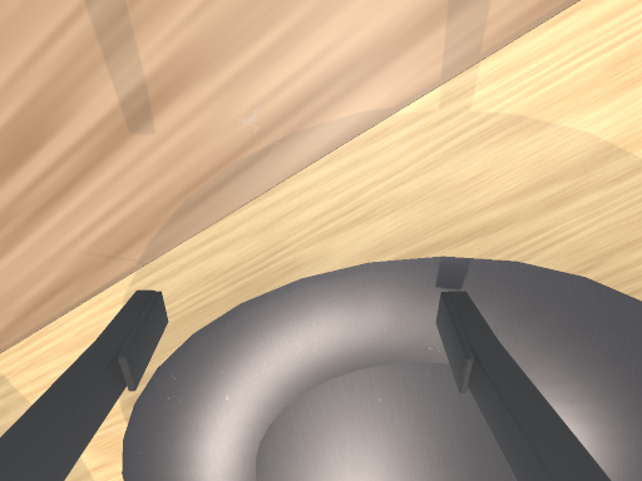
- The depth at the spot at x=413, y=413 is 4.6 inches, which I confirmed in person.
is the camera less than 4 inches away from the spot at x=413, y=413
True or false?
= false
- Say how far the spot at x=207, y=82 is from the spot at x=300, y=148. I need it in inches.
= 0.9
